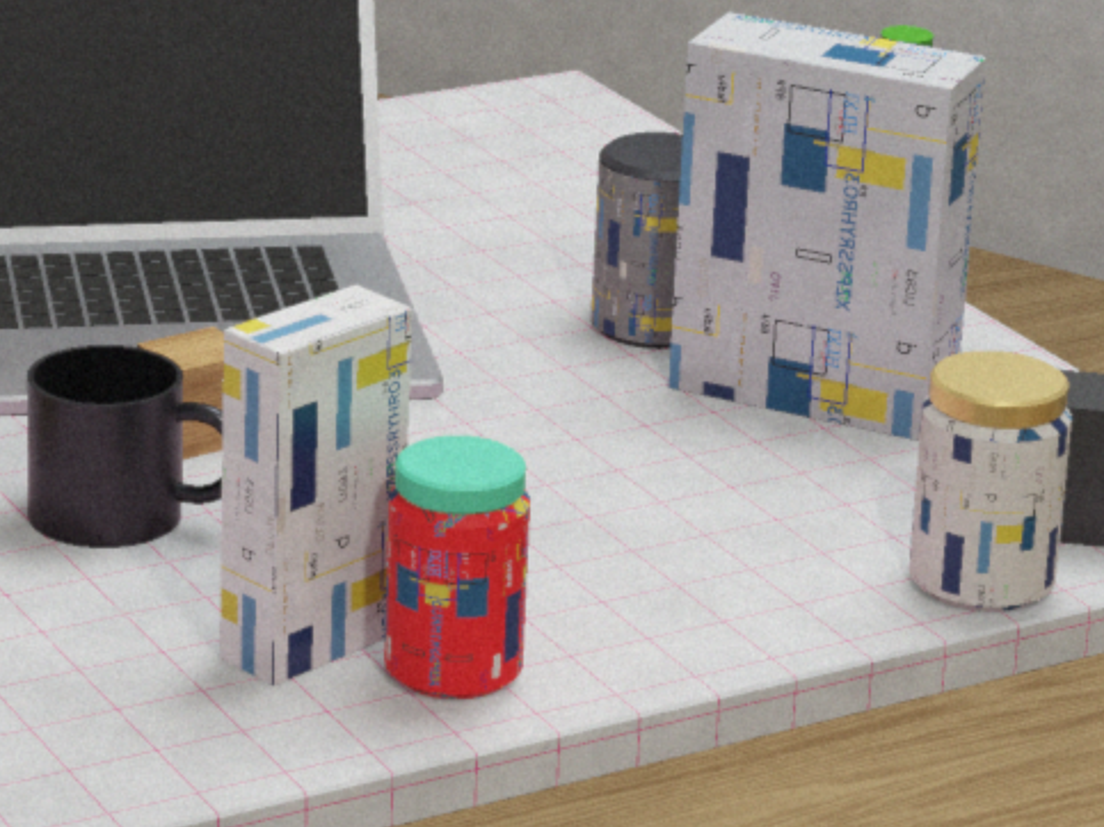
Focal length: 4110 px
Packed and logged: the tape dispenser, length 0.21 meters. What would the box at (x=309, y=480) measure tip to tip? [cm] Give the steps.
Depth ≈ 196.8 cm
Endpoints: (309, 671), (319, 299)
Size in pixels = sqrt((319 - 309)^2 + (671 - 299)^2) = 372 px
Real size = depth * size in pixels / focal length = 196.8 * 372 / 4110 = 17.8 cm
